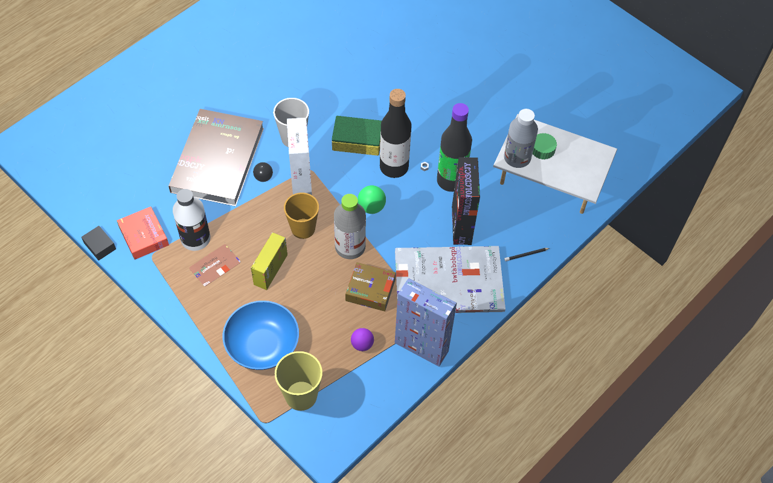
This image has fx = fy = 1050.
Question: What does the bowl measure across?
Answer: 14 centimeters.

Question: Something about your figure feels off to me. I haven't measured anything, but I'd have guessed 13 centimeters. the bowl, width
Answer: 14 centimeters.

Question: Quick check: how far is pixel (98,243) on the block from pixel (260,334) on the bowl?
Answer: 37 centimeters.

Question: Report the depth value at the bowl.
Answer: 196 centimeters.

